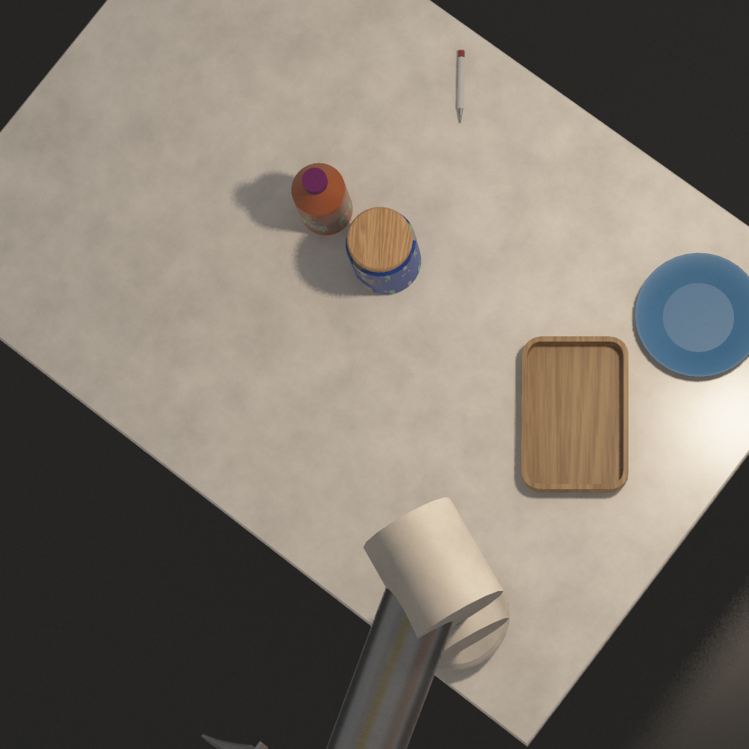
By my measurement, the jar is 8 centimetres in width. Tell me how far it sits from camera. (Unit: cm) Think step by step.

True size ≈ 8.0 cm, as given
Opposite edges: (351, 263), (415, 237)
Size in the image = √((415 − 351)² + (263 − 237)²) = 69 px
Focal length ≈ 2560 px
Depth = focal length × true size / size in the image = 2560 × 8.0 / 69 = 296.8 cm
